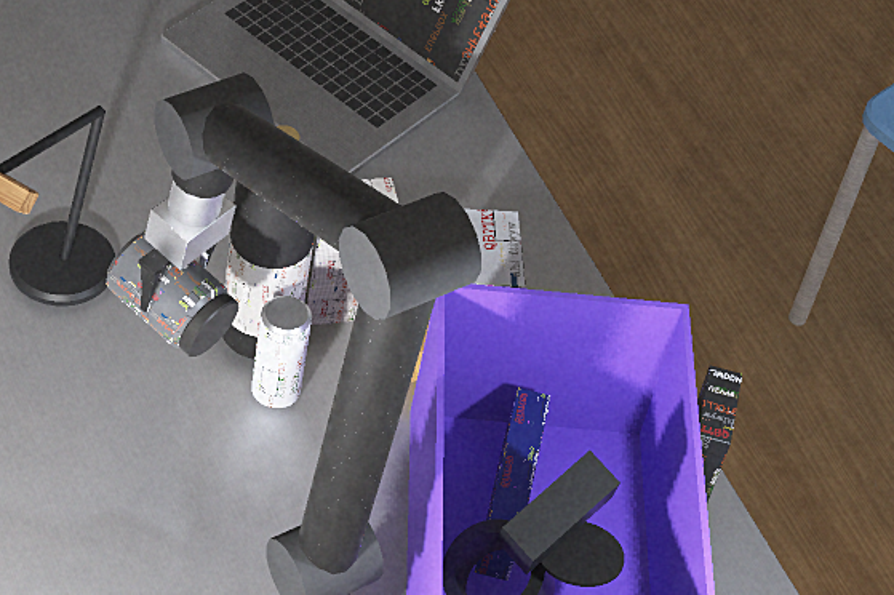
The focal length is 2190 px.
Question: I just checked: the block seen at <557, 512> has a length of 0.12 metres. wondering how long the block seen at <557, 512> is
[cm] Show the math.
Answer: Real size ≈ 12.0 cm (given)
There's nothing to calculate: the length is 12.0 cm.
